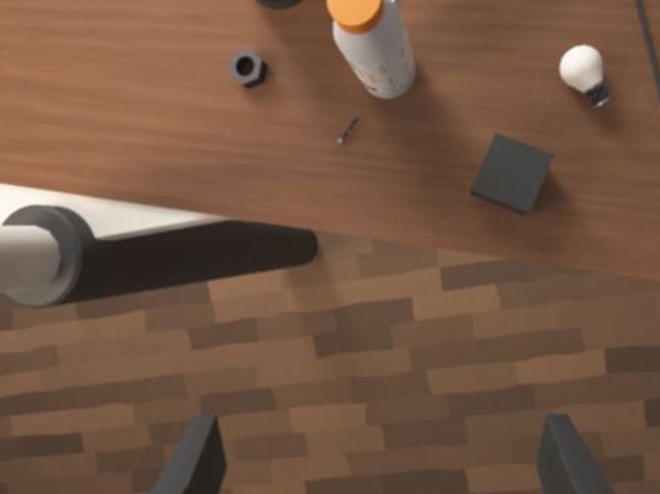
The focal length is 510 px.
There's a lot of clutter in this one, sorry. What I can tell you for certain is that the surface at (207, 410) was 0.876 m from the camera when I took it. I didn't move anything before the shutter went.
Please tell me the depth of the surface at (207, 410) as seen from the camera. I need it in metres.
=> 0.876
